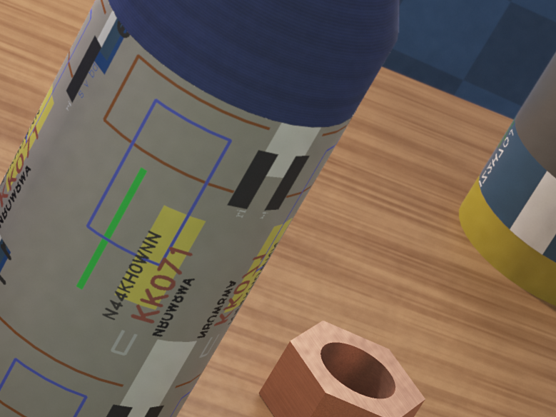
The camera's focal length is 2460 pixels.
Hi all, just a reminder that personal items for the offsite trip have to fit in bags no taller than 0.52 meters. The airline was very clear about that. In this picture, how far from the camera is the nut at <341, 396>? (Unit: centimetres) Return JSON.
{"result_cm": 69.8}
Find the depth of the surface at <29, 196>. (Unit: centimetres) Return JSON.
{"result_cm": 59.4}
